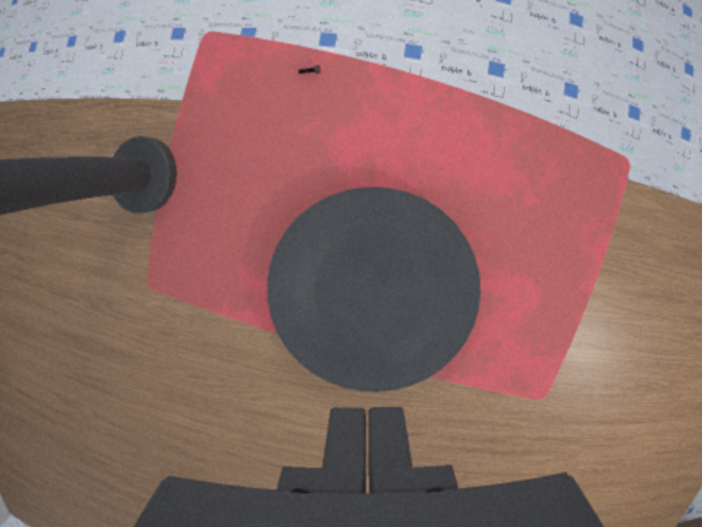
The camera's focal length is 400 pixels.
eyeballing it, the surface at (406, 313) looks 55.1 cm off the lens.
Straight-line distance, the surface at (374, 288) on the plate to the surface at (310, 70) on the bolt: 24.2 cm.
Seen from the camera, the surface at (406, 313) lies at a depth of 42.8 cm.
